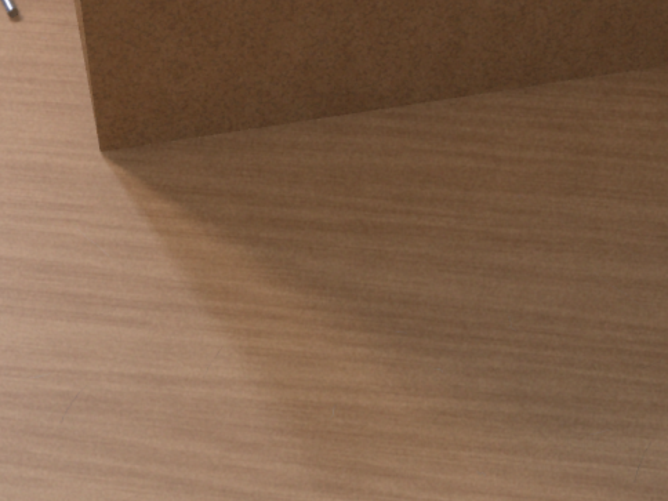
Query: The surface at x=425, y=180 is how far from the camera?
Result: 68.3 centimeters.
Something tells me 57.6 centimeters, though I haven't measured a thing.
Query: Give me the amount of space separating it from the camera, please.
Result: 68.3 centimeters.
